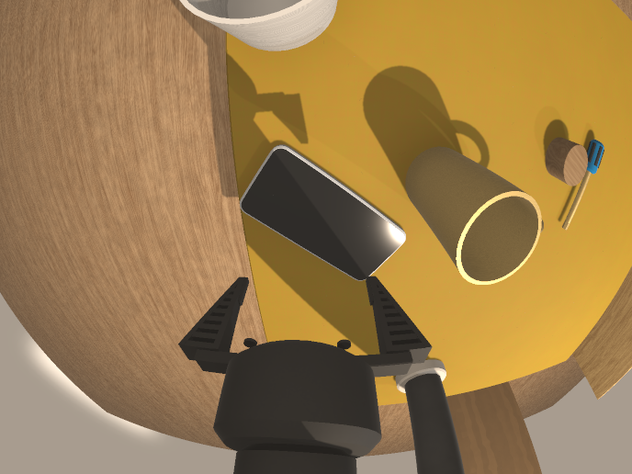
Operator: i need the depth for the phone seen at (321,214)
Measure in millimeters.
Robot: ~233 mm
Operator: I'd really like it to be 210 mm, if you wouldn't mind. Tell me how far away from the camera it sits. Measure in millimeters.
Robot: ~233 mm
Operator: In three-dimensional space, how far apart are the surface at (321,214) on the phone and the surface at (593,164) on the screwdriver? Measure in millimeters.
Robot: ~332 mm
